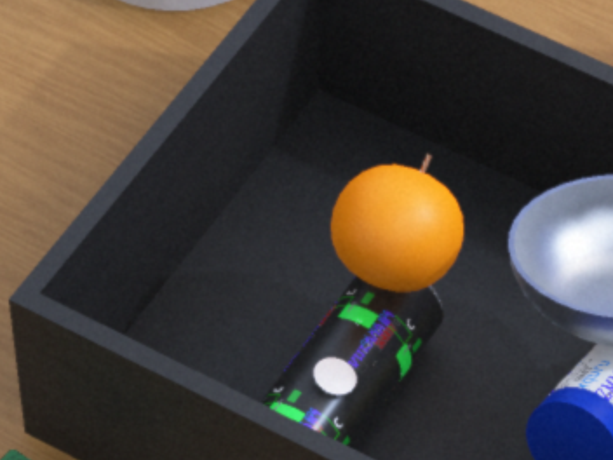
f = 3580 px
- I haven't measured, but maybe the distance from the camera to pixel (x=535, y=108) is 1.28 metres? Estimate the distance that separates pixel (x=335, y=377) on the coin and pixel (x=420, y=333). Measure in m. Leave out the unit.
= 0.07
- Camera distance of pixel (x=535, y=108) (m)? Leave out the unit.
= 1.99
